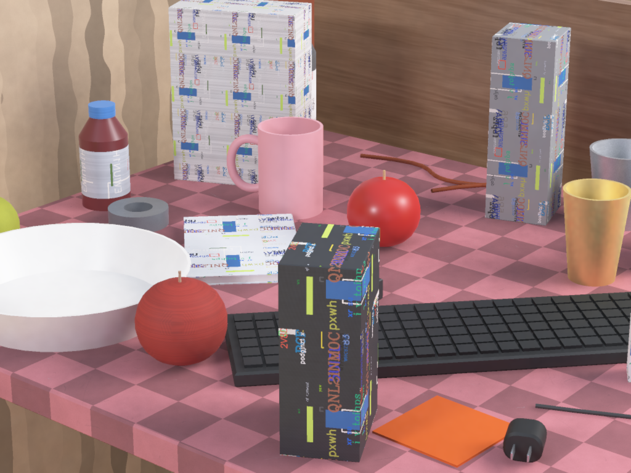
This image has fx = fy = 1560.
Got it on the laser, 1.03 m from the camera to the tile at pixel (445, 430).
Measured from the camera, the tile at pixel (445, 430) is 1.03 m away.
